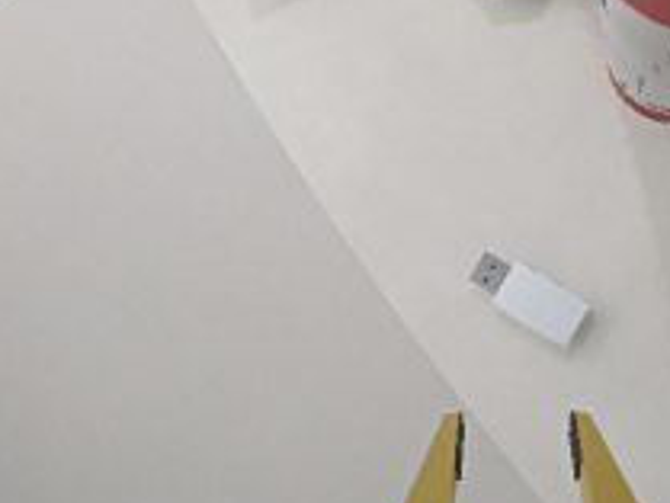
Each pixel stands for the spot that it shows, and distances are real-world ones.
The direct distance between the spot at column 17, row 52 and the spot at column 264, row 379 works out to 29 cm.
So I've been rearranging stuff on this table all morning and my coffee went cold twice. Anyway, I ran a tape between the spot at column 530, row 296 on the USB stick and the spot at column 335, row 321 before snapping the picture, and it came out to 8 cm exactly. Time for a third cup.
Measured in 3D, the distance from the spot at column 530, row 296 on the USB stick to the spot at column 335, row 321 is 8 cm.
